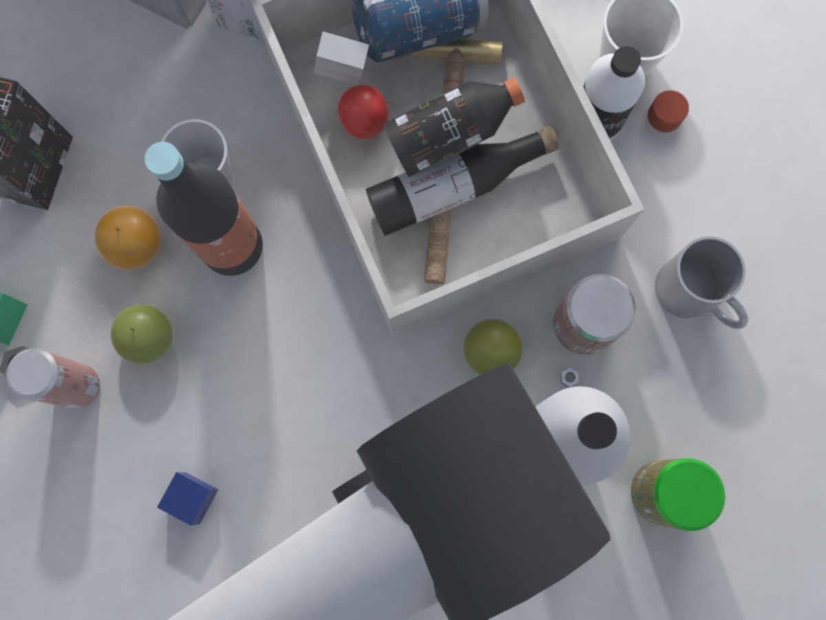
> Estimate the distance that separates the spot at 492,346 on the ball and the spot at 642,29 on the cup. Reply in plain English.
That's roughly 0.445 meters.
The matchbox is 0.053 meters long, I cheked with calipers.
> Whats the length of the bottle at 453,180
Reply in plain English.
0.235 meters, roughly.
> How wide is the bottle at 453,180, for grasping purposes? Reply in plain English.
I'd put it at 0.055 meters.
